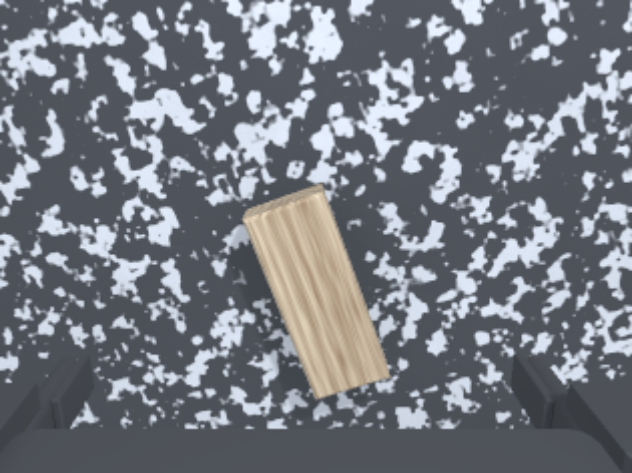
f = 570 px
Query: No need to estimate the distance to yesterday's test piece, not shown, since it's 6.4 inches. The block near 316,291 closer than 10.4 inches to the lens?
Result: Yes.
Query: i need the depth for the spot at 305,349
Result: 8.4 inches.
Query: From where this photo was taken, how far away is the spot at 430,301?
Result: 8.9 inches.
